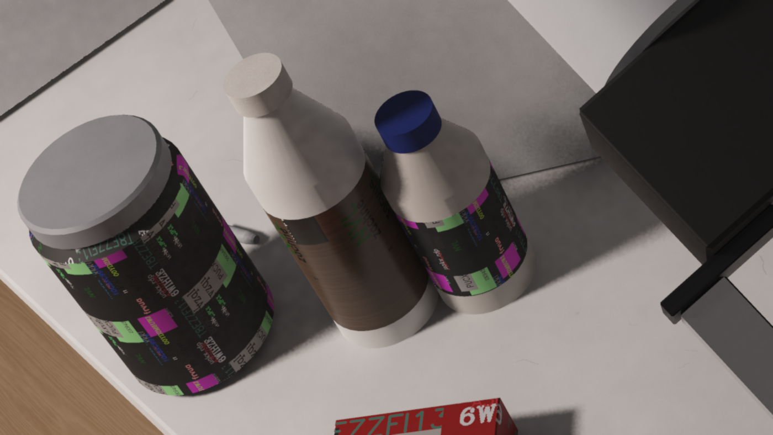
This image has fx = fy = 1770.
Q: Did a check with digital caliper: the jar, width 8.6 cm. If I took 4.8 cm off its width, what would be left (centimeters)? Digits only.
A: 3.8
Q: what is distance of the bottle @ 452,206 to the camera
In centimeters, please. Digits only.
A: 85.6
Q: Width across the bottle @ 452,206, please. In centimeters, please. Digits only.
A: 5.3
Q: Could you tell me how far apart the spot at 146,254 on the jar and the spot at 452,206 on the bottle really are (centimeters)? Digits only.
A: 15.4
